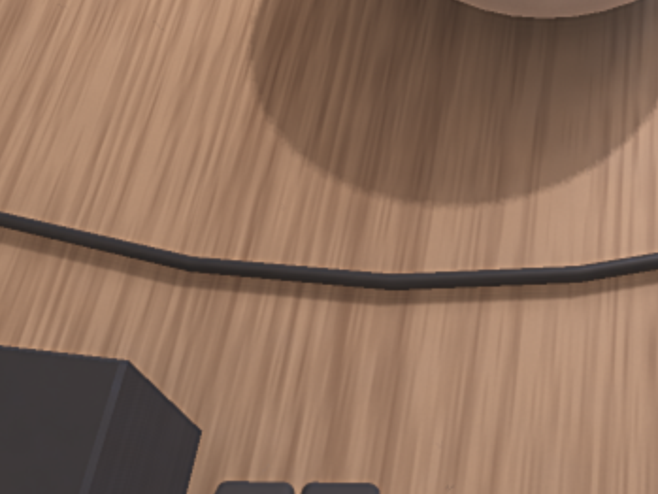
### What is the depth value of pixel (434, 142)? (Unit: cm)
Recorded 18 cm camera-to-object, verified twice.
18 centimeters.

